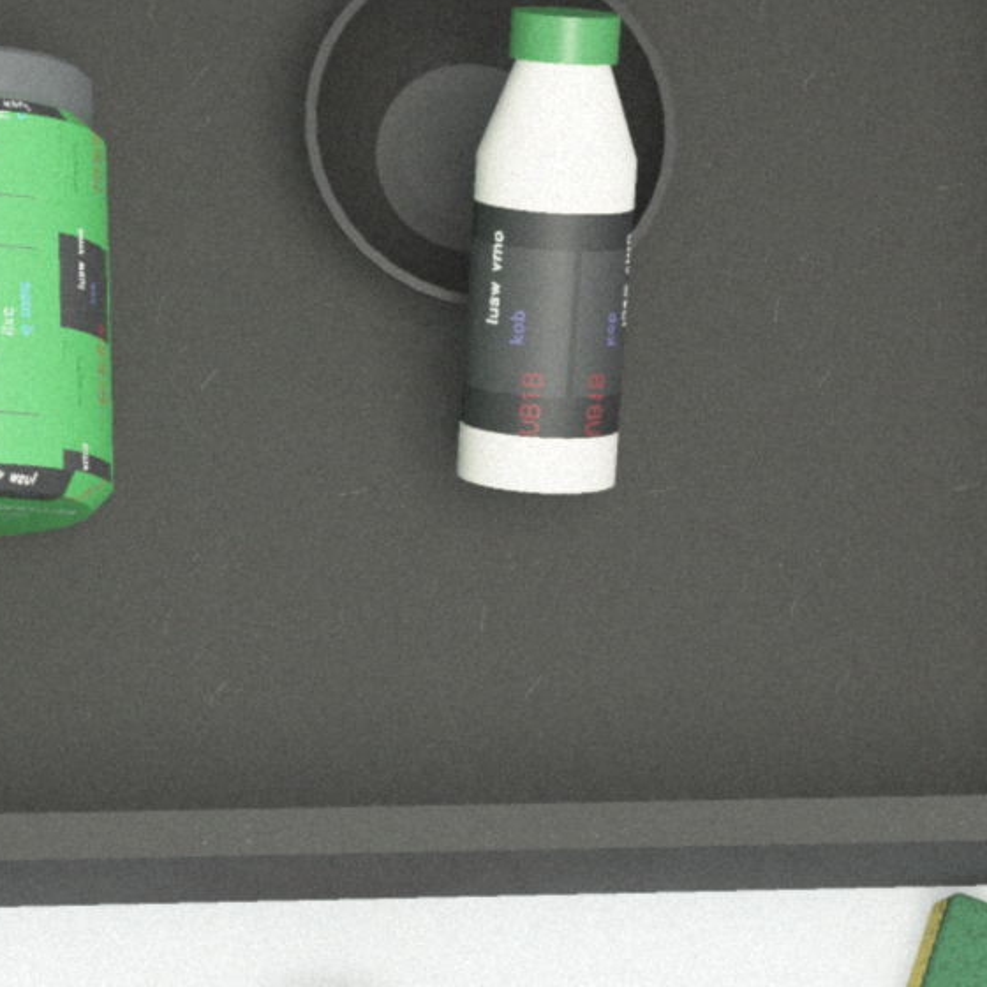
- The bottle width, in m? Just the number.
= 0.04
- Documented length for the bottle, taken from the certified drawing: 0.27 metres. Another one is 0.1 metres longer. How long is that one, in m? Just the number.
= 0.37
